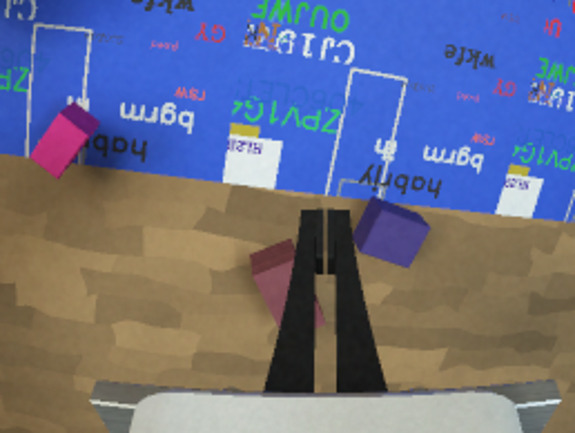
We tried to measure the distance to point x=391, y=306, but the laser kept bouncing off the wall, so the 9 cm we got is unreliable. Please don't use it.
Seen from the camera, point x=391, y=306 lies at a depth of 40 cm.
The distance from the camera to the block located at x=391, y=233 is 34 cm.
